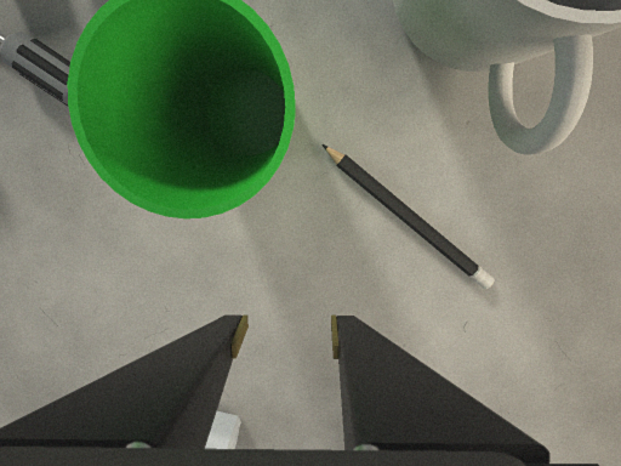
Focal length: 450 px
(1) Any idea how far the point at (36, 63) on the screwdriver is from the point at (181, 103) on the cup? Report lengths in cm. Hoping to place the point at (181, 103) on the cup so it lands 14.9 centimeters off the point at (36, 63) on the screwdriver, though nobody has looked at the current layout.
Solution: 7.9 cm
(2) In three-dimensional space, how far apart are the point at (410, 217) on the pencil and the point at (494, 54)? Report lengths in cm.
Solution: 8.9 cm
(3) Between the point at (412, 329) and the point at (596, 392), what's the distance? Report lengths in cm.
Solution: 11.1 cm
